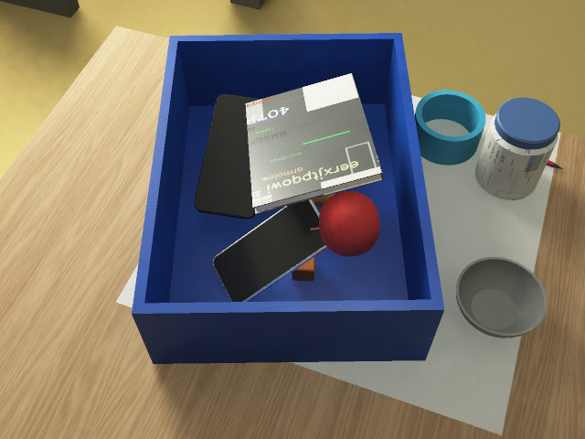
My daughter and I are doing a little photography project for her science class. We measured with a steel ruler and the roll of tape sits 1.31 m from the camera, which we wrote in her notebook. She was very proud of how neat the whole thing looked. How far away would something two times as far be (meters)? 2.62
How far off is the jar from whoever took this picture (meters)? 1.11
